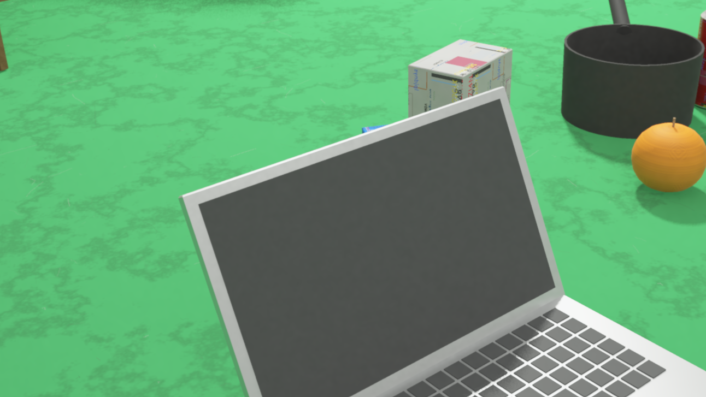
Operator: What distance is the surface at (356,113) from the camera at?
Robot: 1.226 m
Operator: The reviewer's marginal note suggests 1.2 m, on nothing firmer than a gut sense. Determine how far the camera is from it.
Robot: 1.226 m
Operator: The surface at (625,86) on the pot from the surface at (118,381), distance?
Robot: 0.686 m
